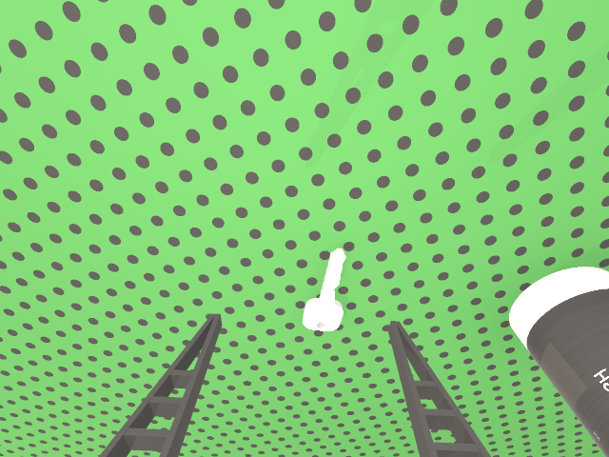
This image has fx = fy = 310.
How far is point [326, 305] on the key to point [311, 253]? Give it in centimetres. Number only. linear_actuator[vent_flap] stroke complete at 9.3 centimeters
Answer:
3
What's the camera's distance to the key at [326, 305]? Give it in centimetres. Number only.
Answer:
15
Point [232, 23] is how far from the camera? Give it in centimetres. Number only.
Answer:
9
